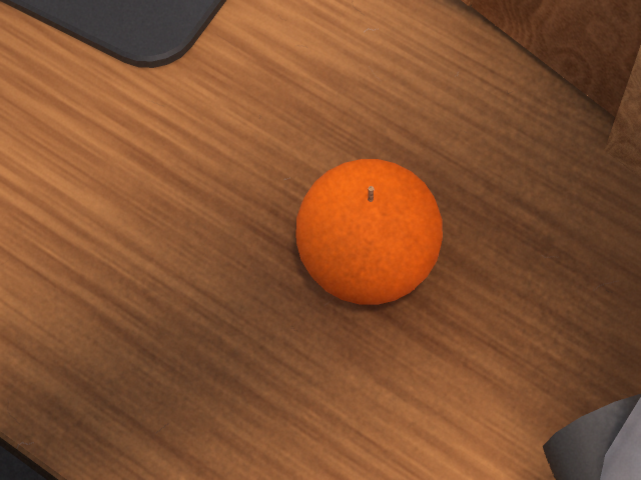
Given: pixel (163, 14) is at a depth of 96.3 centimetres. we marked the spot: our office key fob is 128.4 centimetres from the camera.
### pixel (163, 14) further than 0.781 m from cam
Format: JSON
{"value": true}

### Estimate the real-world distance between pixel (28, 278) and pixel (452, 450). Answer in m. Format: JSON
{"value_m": 0.294}

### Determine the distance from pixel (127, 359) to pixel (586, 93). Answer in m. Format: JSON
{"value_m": 0.357}

